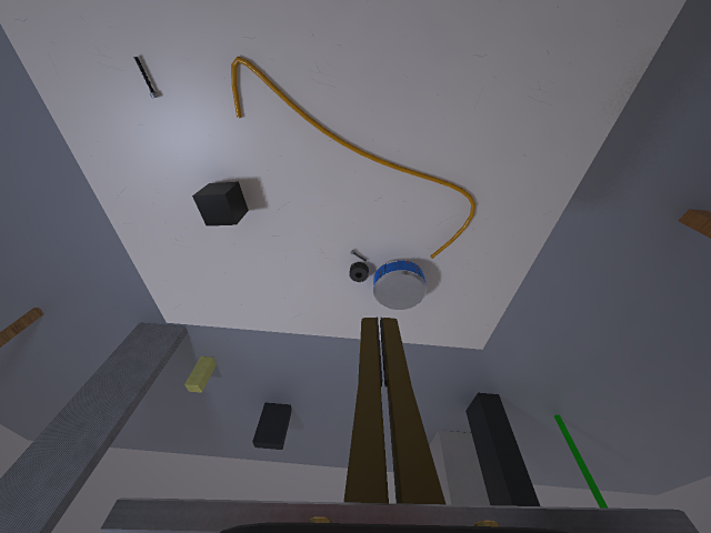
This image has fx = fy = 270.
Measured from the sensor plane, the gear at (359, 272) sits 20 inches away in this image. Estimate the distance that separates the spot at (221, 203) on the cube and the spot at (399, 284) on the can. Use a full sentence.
The vector from the spot at (221, 203) on the cube to the spot at (399, 284) on the can has a length of 12.1 inches.

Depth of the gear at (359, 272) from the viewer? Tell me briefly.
The depth of the gear at (359, 272) is 20 inches.

